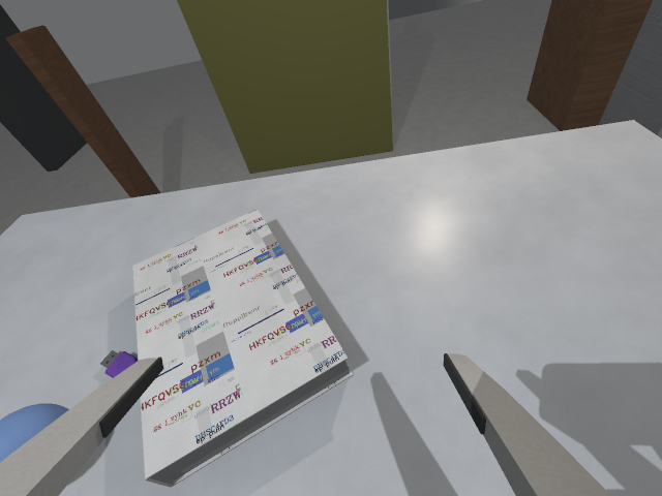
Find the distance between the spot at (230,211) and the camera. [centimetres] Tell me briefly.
Looks like 36.9 cm.

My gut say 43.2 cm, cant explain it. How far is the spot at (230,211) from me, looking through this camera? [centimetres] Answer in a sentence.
I'd estimate 36.9 cm.

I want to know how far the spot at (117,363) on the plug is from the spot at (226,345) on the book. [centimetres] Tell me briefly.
Estimated: 9.9 cm.

